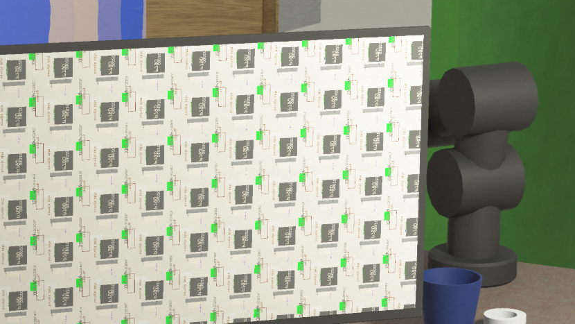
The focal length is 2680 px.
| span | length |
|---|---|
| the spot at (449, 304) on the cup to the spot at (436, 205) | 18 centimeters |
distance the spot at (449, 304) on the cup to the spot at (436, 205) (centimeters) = 18
